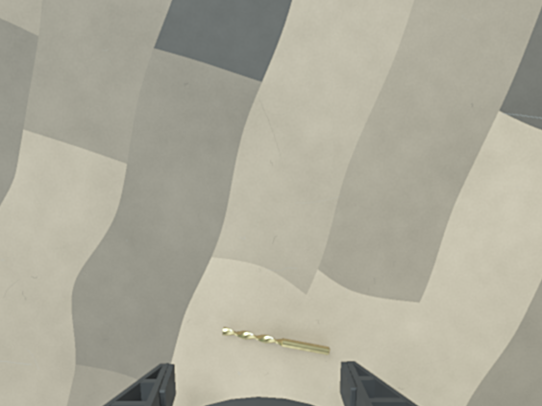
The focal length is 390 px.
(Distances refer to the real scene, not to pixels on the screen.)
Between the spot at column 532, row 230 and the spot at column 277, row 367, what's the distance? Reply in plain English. approx 13.3cm
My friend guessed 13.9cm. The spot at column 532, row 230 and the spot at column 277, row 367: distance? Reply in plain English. Straight line: 13.3cm.
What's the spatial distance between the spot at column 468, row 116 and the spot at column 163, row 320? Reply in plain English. Around 16.4cm, point to point.
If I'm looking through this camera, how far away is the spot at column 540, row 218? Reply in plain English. 17.8cm.
